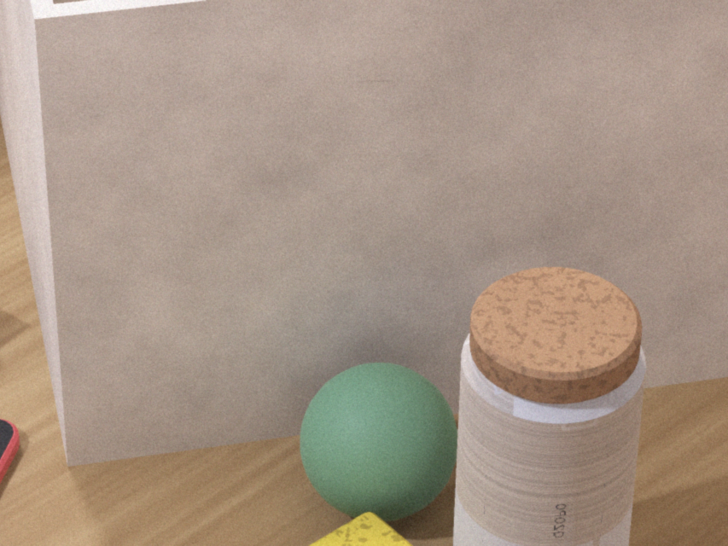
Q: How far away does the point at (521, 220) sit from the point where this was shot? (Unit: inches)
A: ~45.4 inches.
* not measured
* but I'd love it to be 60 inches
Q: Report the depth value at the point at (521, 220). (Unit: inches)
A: ~45.4 inches.
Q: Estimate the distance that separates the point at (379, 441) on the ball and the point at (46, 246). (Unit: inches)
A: ~5.9 inches.
